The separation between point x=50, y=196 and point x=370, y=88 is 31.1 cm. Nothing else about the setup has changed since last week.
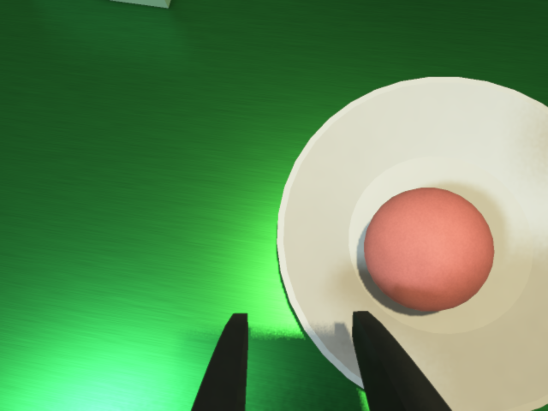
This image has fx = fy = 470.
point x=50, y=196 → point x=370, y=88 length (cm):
31.1
